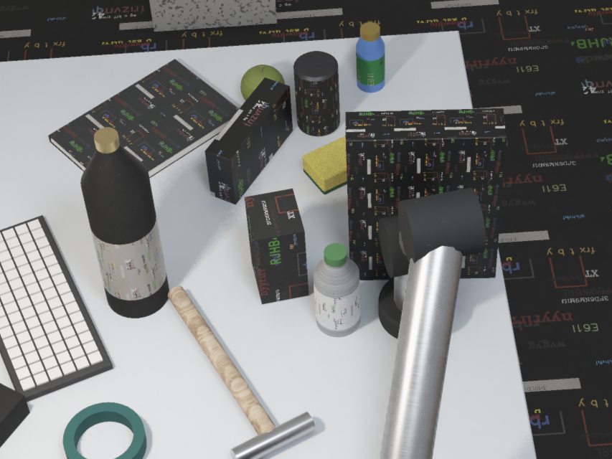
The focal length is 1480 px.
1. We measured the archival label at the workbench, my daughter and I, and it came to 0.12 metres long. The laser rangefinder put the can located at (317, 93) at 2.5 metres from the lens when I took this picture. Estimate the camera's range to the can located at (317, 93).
2.5 metres
